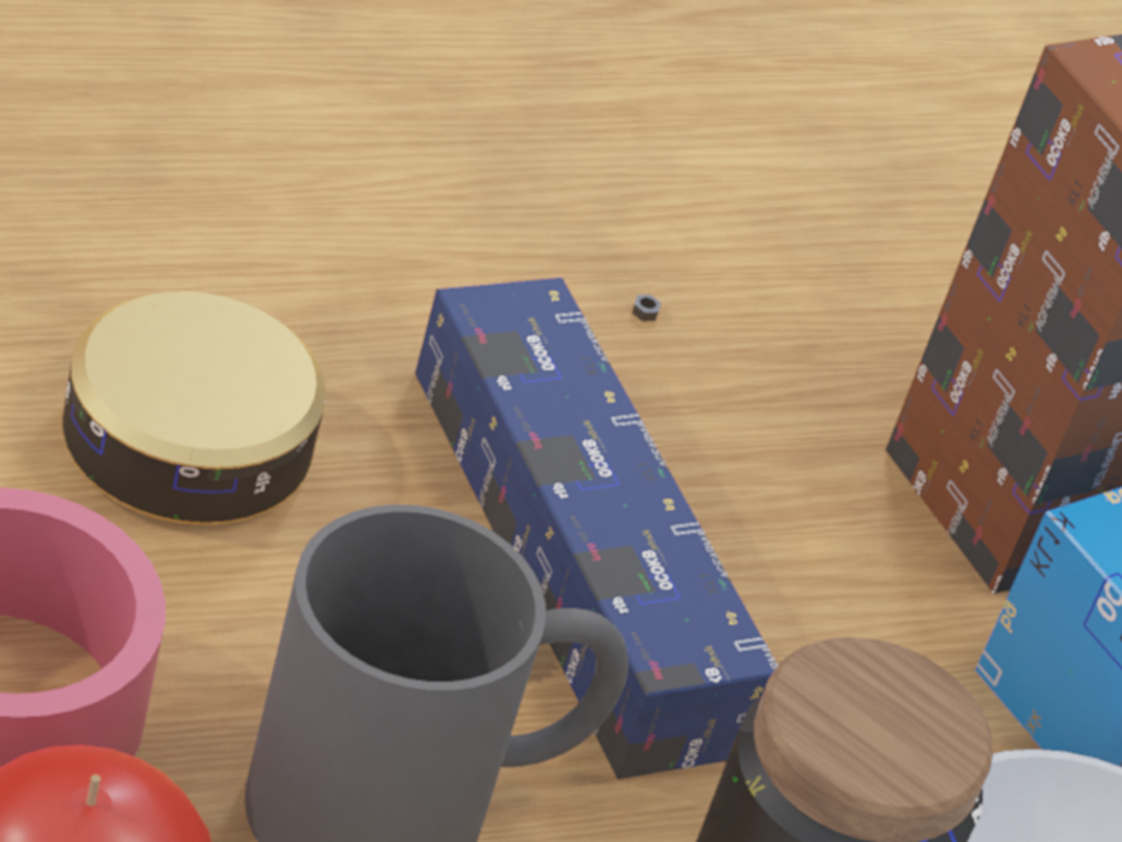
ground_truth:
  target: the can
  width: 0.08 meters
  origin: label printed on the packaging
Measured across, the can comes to 0.08 meters.
